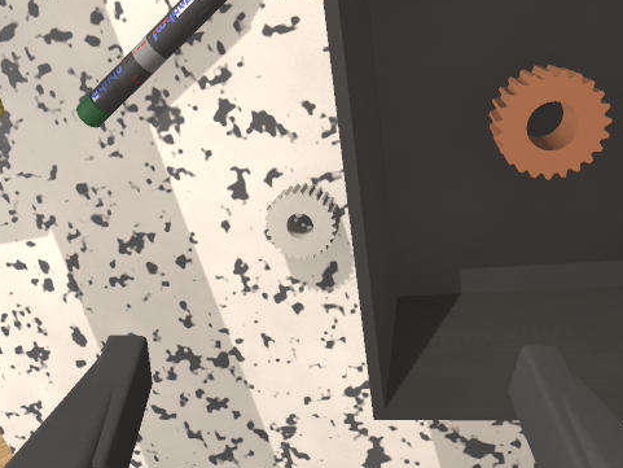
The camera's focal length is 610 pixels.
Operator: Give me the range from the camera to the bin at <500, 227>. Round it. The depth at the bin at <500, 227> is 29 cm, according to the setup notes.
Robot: 29 cm
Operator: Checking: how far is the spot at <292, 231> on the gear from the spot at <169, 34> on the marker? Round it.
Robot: Approx. 11 cm
